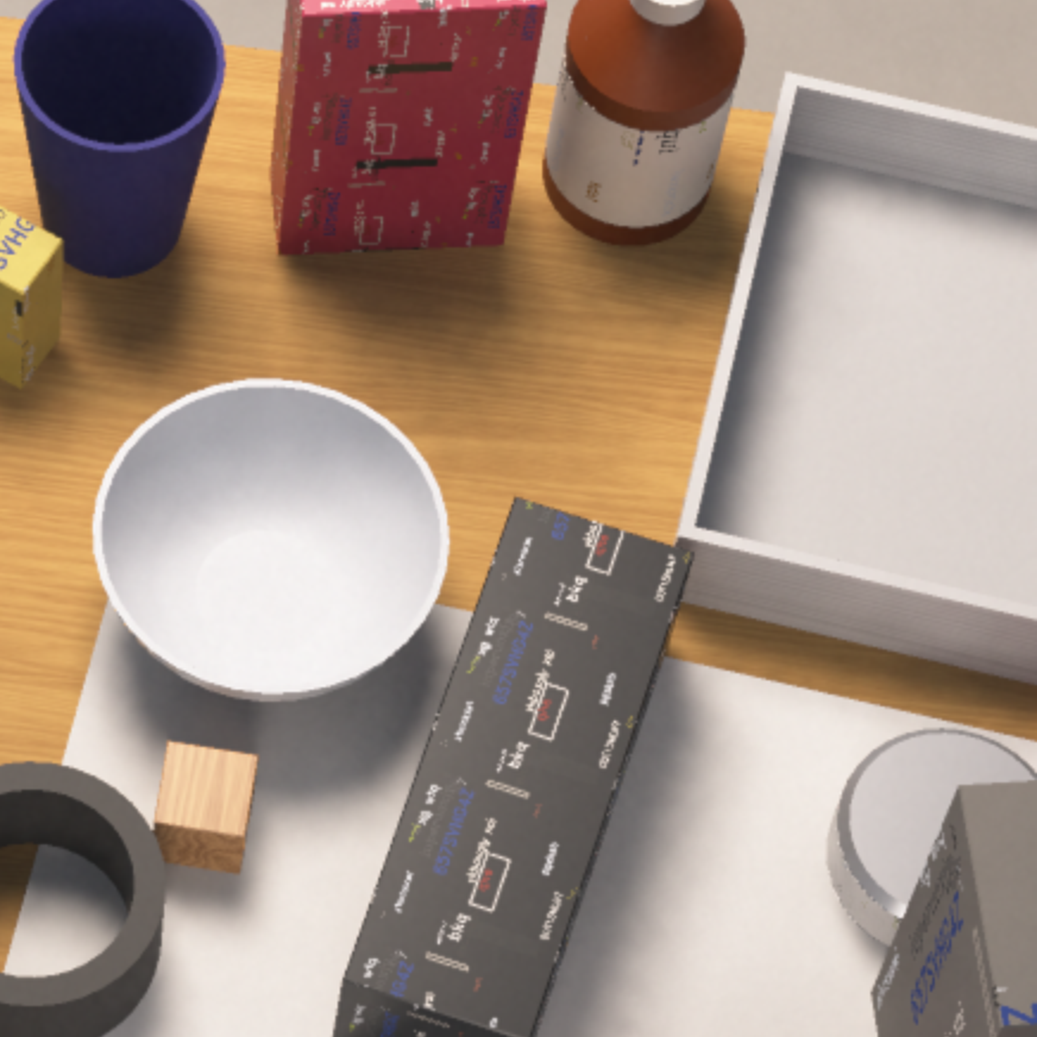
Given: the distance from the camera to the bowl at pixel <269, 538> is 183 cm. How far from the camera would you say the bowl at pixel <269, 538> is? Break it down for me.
Distance ≈ 183.0 cm, as given
So the depth is 183.0 cm.
